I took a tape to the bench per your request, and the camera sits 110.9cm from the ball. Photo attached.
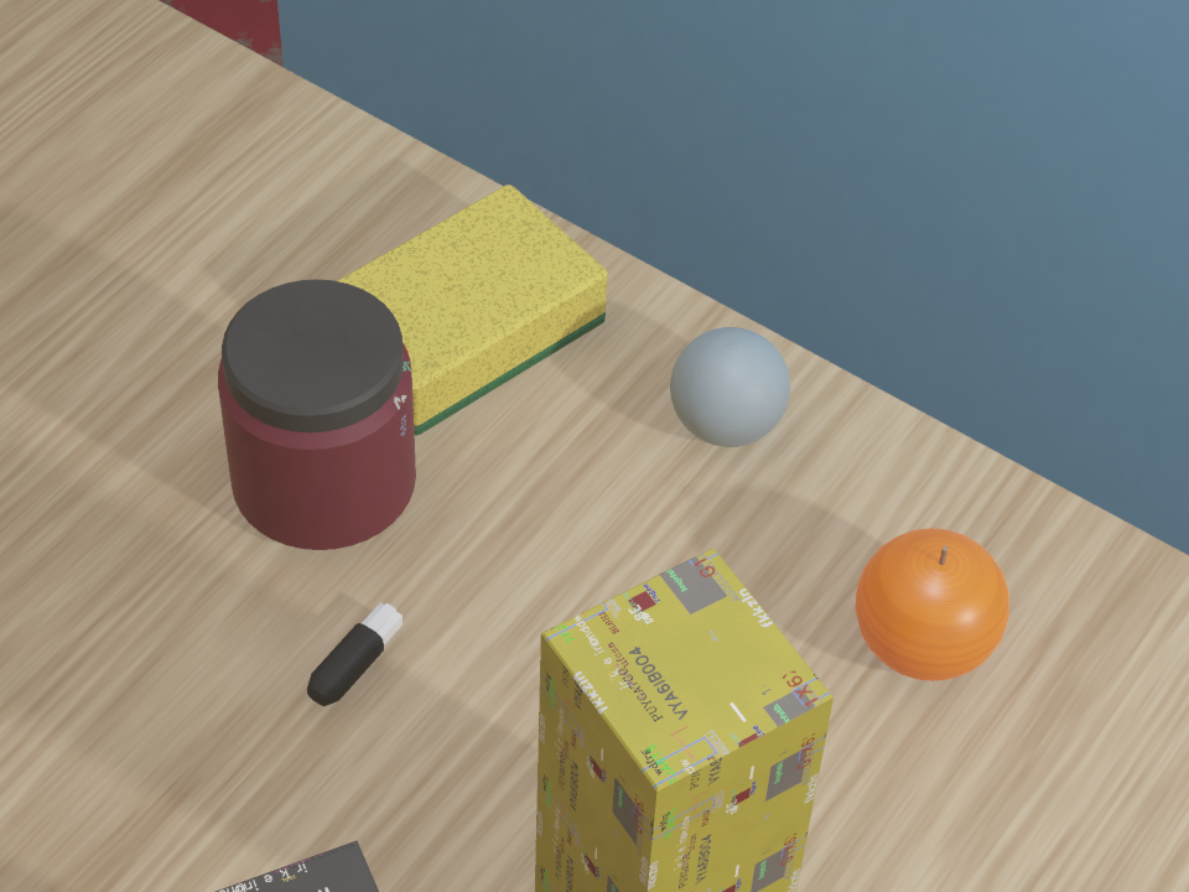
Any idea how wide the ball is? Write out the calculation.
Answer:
Depth: about 110.9 cm (from the question)
Opposite edges: (670, 387), (789, 387)
Size in pixels = 789 - 670 = 119 px
Focal length: about 2510 px
Physical size = depth * size in pixels / focal length = 110.9 * 119 / 2510 = 5.3 cm
